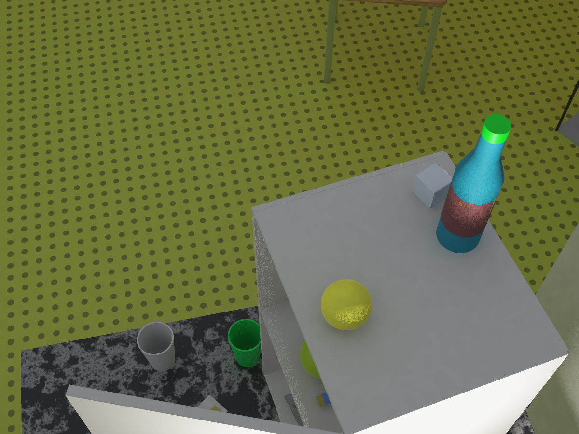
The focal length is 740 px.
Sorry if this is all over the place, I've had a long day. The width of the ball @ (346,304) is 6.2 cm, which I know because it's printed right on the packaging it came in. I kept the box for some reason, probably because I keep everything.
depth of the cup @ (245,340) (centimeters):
156.8
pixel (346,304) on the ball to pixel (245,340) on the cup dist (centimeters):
71.2
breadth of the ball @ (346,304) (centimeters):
6.2
